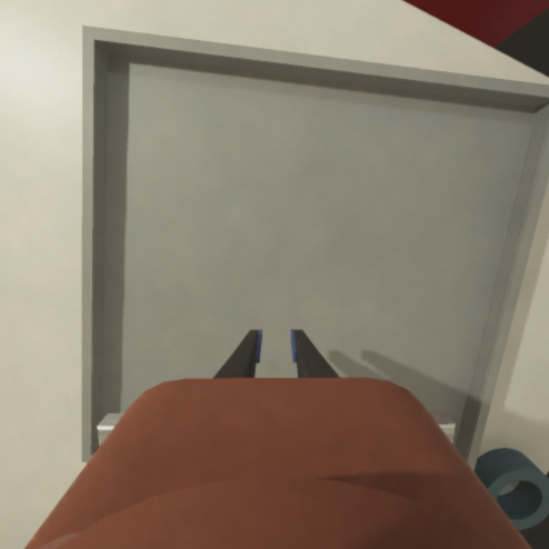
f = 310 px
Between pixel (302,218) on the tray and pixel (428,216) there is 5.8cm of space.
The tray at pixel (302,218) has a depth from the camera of 14.3cm.
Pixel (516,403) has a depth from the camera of 16.6cm.
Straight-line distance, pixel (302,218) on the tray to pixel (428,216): 5.8cm.
